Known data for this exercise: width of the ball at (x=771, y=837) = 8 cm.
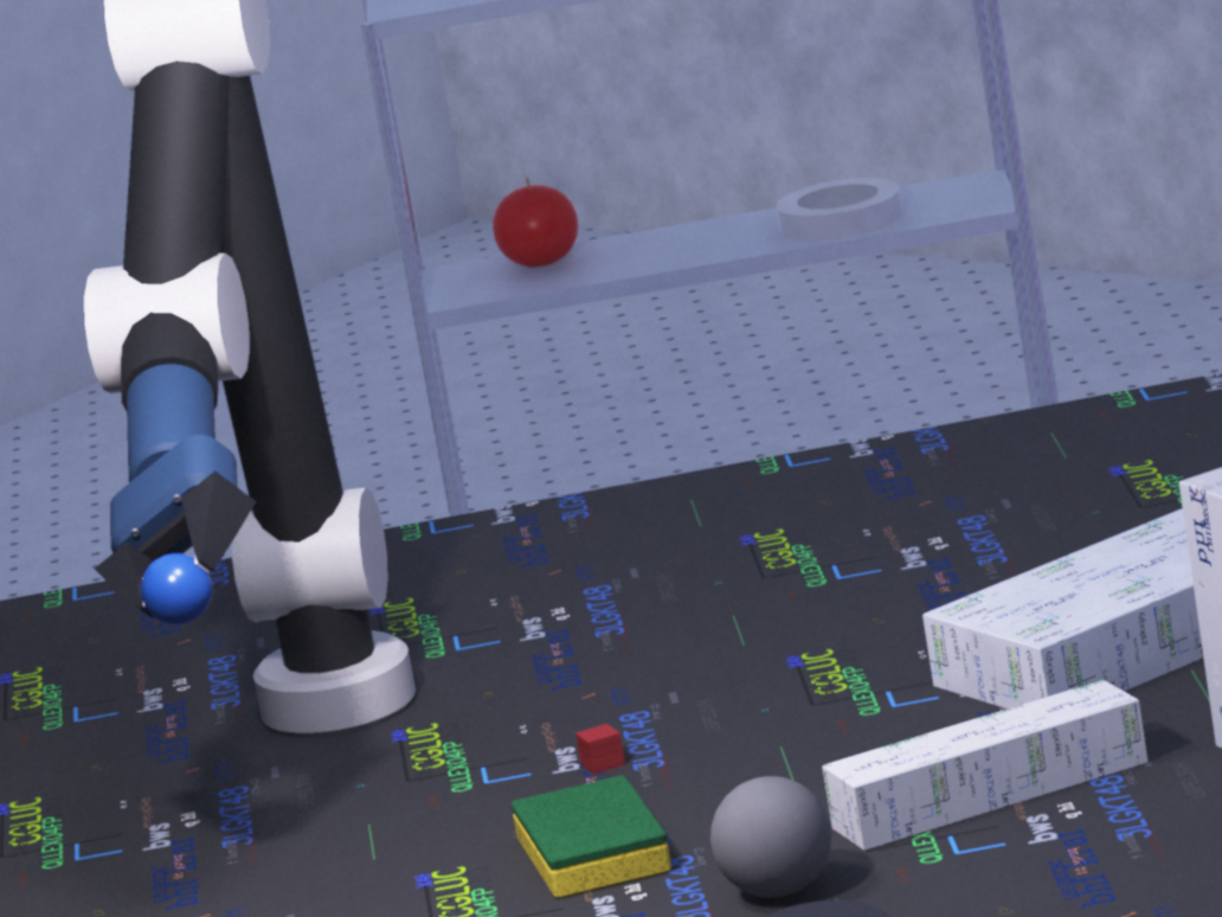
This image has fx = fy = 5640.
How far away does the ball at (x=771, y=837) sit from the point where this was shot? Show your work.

Real size ≈ 8.0 cm (from the question)
Edge pixels: (728, 794), (814, 879)
Apparent size = sqrt((814 - 728)^2 + (879 - 794)^2) = 121 px
Depth = focal length * real size / apparent size = 5640 * 8.0 / 121 = 372.9 cm
